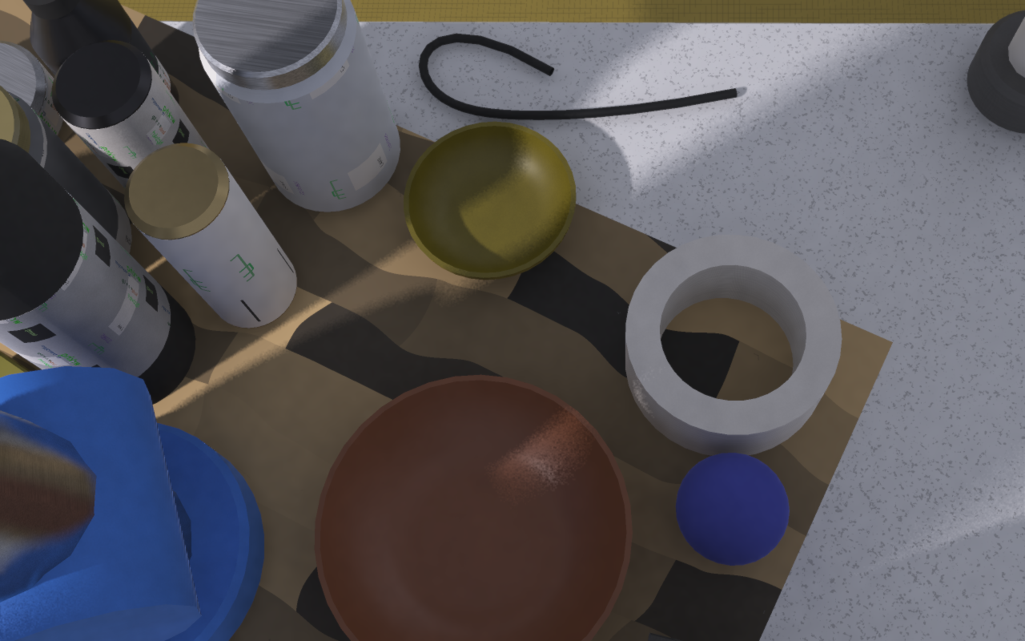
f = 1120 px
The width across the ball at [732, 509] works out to 5.6 cm.
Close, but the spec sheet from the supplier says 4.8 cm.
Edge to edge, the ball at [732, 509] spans 4.8 cm.
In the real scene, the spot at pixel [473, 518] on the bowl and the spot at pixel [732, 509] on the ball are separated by 12.4 cm, point to point.
